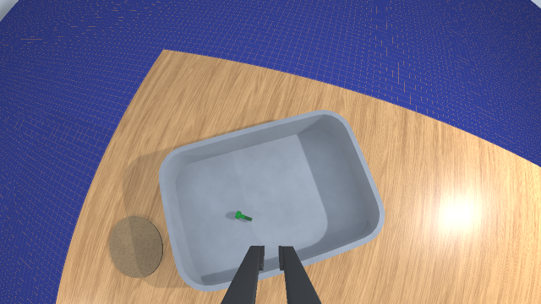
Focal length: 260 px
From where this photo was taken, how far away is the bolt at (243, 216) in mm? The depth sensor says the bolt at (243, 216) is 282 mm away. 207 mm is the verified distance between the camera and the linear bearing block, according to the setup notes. 282 mm
